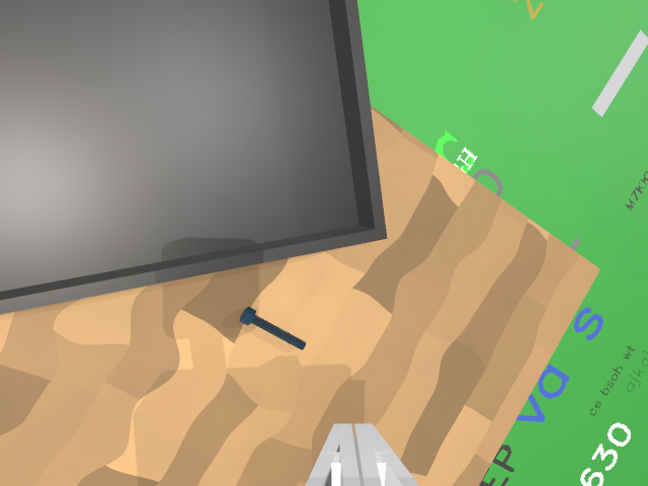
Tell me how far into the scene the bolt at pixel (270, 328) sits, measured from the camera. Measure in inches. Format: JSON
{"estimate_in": 8.8}

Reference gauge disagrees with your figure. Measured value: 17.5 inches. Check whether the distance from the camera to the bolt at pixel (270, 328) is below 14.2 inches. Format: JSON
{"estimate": false}

